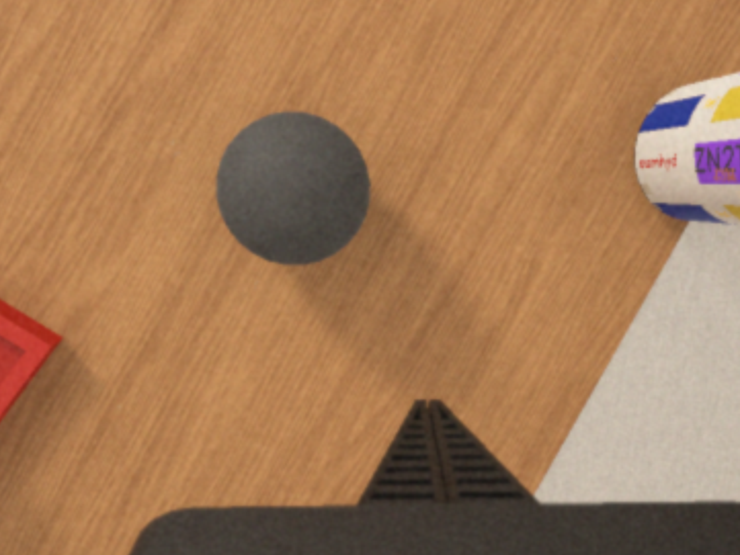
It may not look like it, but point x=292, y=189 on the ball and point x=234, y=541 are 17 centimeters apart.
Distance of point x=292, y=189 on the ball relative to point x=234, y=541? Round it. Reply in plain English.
17 centimeters
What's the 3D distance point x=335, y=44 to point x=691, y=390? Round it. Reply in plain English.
I get 29 centimeters.
